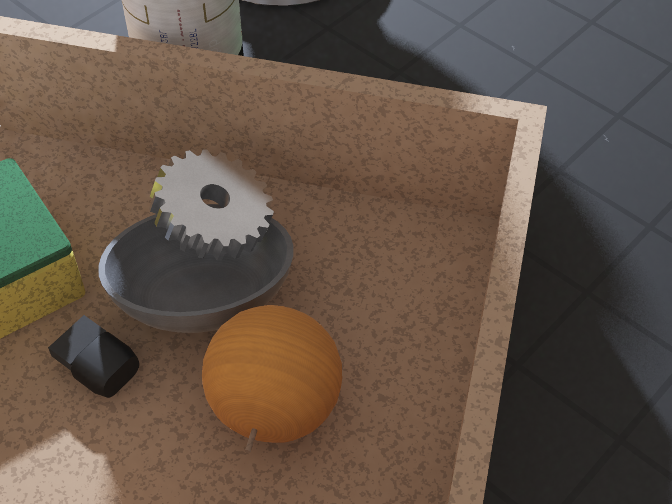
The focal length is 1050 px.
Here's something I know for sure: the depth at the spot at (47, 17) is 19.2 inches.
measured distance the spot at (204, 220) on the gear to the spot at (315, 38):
5.8 inches
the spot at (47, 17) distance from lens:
19.2 inches
